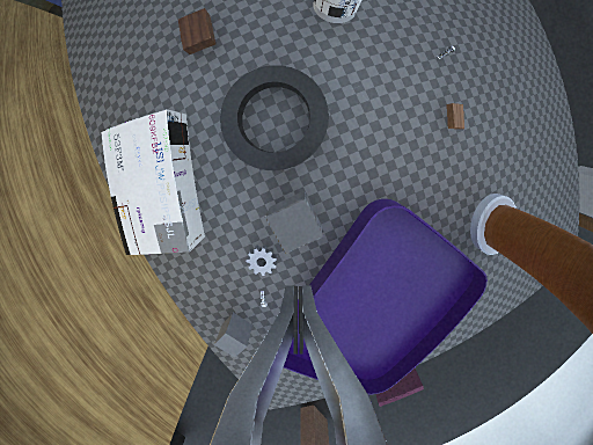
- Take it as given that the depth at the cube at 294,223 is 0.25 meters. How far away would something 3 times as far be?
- 0.75 meters
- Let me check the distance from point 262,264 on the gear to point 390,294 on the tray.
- ~0.184 meters
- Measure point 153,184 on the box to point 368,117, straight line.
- ~0.251 meters
